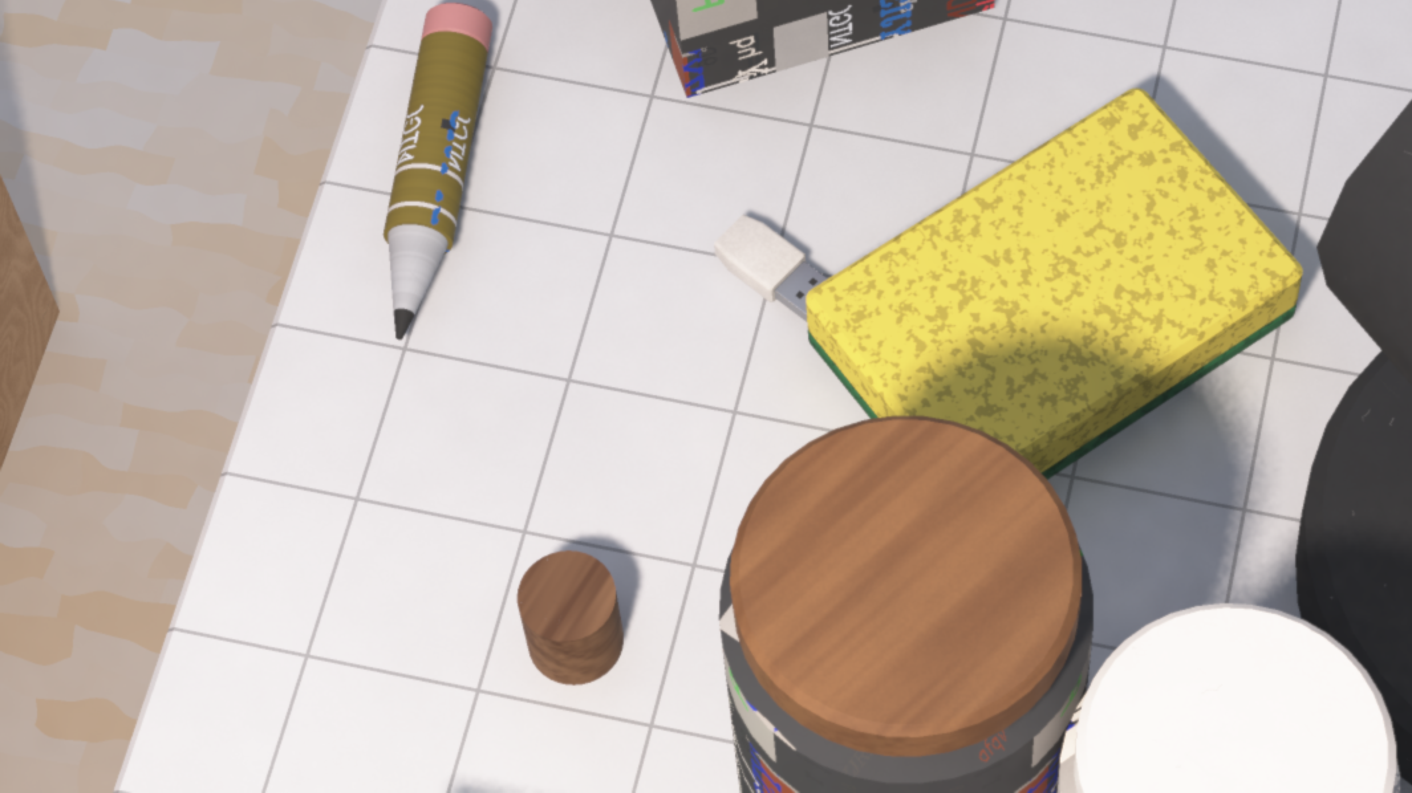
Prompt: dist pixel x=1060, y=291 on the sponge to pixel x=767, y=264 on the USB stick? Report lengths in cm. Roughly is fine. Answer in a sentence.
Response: Taking depth into account, pixel x=1060, y=291 on the sponge and pixel x=767, y=264 on the USB stick are 8 centimeters apart.

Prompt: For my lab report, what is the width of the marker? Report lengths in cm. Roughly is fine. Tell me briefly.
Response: The width of the marker is 2 centimeters.

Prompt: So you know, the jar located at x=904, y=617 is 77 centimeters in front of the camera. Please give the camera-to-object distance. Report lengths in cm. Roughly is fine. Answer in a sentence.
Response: Relative to the camera, the jar located at x=904, y=617 sits at a depth of 77 centimeters.

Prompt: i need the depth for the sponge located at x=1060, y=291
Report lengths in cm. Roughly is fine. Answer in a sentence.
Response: The distance between the lens and the sponge located at x=1060, y=291 is 95 centimeters.

